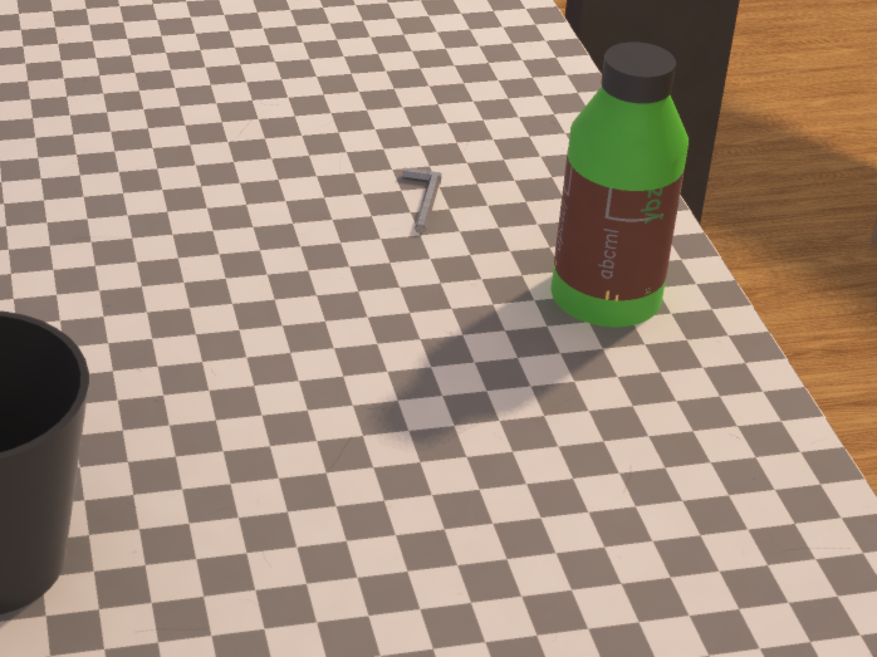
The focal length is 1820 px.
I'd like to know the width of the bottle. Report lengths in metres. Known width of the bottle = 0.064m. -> 0.064m.
